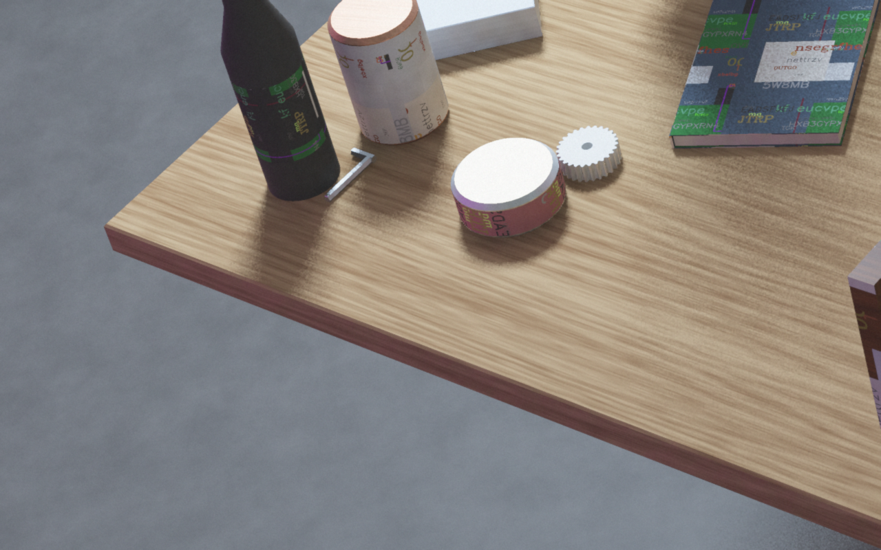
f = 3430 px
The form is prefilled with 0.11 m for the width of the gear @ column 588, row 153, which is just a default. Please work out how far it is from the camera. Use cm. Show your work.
True size ≈ 4.8 cm
Edges: (559, 161), (619, 146)
Apparent size = sqrt((619 - 559)^2 + (161 - 146)^2) = 62 px
Depth = focal length * true size / apparent size = 3430 * 4.8 / 62 = 265.5 cm
